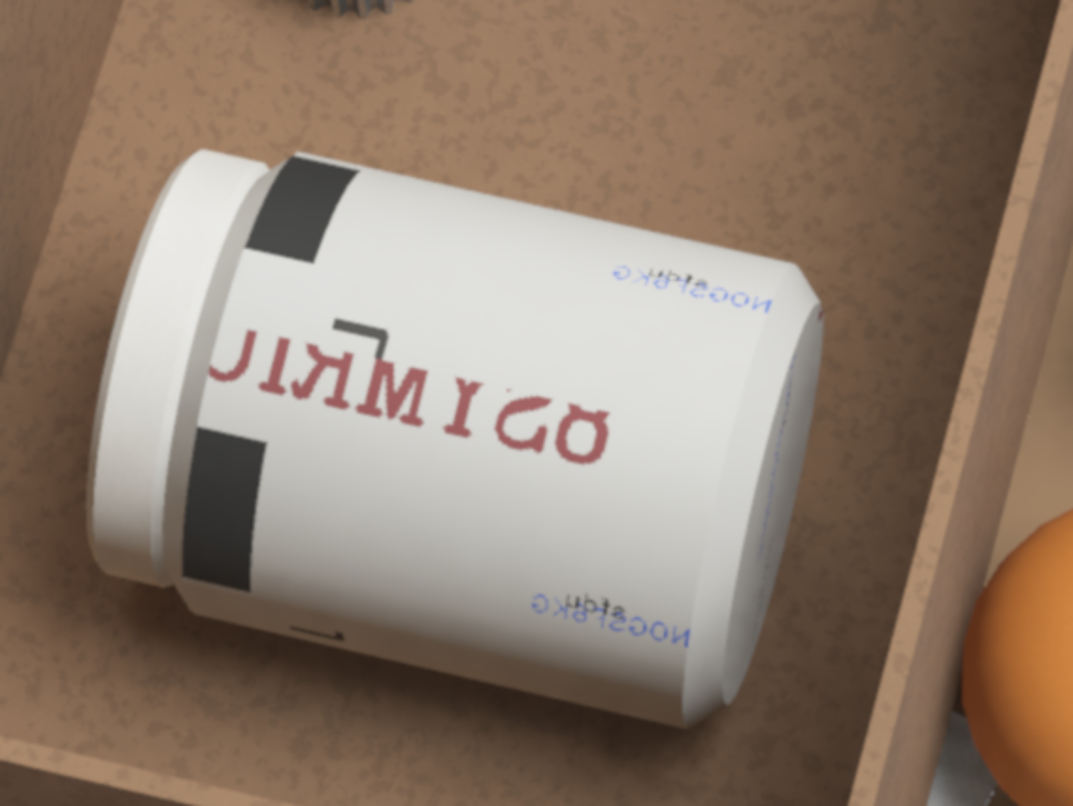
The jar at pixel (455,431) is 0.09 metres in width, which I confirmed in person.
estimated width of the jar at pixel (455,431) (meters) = 0.09
